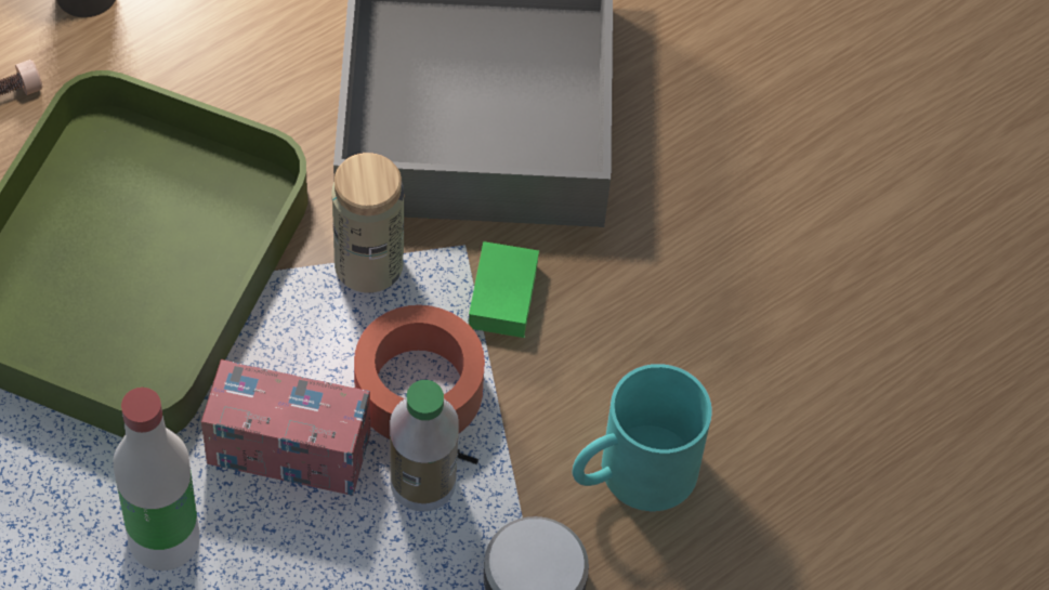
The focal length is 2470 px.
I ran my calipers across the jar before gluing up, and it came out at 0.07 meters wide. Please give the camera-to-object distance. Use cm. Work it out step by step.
Physical span ≈ 7.0 cm, as given
Edge pixels: (332, 223), (403, 223)
Span in the image = 403 − 332 = 71 px
Distance from the camera = focal length × physical span ÷ span in the image = 2470 × 7.0 ÷ 71 = 243.5 cm
